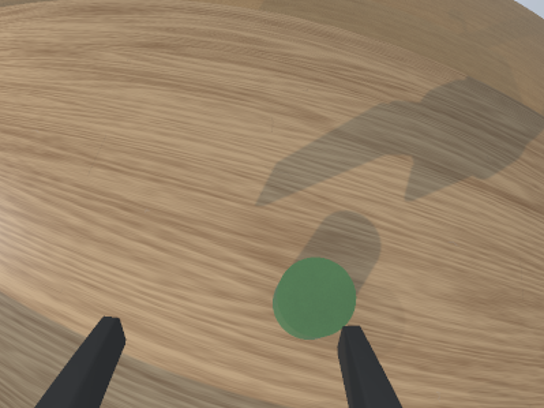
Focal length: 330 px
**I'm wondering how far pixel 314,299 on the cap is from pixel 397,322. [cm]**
6 cm.

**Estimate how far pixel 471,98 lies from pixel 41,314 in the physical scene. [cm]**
39.5 cm.

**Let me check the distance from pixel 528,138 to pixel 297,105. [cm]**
24.7 cm.

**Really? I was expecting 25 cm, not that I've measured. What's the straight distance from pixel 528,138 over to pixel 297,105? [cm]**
24.7 cm.

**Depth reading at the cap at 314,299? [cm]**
15.8 cm.

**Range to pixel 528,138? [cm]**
26.8 cm.

